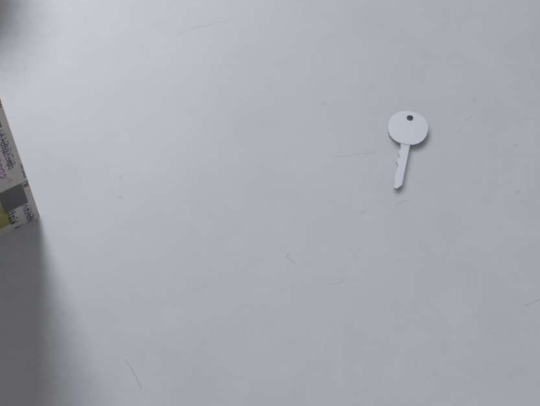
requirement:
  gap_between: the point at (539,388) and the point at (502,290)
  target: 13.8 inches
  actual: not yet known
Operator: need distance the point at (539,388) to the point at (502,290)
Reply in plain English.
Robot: My estimate is 2.3 inches.
